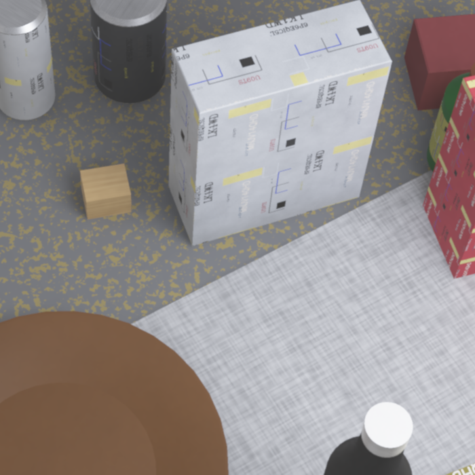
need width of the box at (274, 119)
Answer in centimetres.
about 18 centimetres
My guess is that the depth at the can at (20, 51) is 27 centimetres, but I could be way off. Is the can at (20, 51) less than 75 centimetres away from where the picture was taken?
nope
